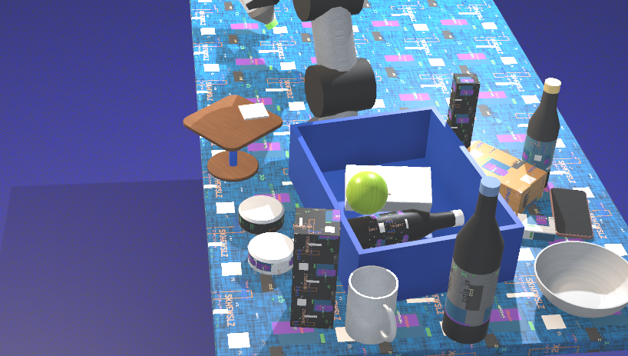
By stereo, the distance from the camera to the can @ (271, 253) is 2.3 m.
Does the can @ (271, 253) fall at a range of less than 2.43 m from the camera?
yes
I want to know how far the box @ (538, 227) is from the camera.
2.45 m
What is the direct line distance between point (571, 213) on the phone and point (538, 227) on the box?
0.13 m
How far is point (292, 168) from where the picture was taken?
2.57 m
